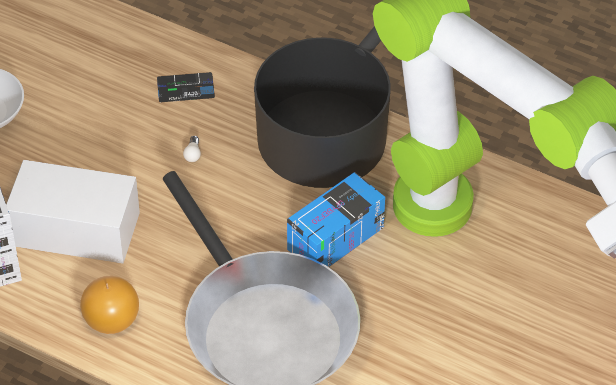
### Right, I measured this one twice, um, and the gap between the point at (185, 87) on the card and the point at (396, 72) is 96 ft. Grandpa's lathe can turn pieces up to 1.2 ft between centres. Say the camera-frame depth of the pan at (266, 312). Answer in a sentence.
I'd say 9 ft.

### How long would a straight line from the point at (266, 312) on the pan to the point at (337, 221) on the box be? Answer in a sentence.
It's about 0.5 ft.

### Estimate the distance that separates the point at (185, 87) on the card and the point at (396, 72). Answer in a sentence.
It looks closer to 3.9 ft, so I'd double-check that 96 ft.

